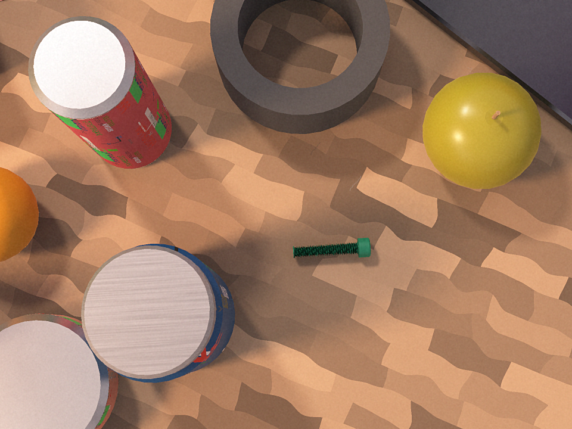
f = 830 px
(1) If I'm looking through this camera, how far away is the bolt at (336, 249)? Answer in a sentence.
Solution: The distance from the camera to the bolt at (336, 249) is 521 millimeters.
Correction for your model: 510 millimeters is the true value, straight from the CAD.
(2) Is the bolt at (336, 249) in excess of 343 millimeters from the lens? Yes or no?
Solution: Yes.
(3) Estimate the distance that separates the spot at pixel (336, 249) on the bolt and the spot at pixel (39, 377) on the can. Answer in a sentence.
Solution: The spot at pixel (336, 249) on the bolt and the spot at pixel (39, 377) on the can are 189 millimeters apart.
